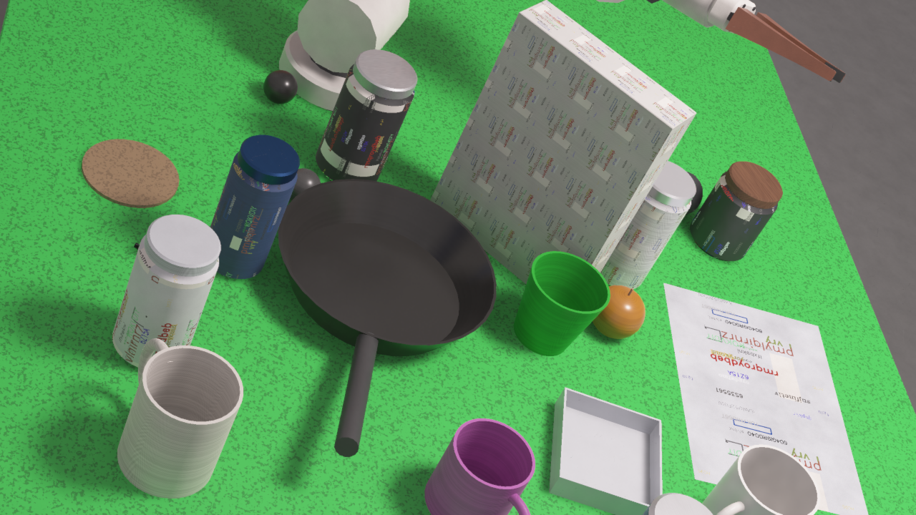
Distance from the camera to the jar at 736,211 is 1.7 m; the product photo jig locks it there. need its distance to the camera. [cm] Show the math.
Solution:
Depth = 170.0 cm (from the question)
Answer: 170.0 cm
